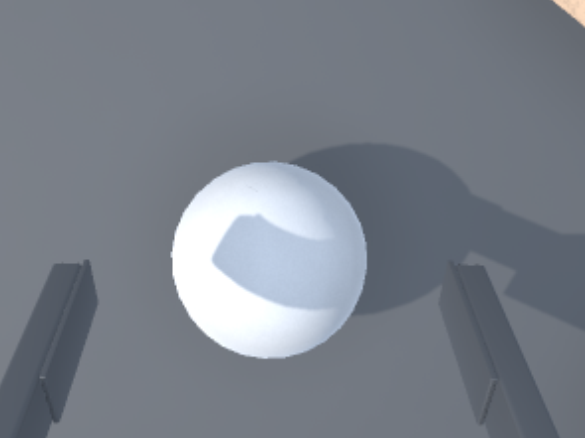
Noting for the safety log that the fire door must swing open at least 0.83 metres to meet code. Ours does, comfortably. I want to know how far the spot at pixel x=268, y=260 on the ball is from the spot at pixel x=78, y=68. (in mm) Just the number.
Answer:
118
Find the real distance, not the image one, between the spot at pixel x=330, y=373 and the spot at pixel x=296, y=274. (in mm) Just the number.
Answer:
88
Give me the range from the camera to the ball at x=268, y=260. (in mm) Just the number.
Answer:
178
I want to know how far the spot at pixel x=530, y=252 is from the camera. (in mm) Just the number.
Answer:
251
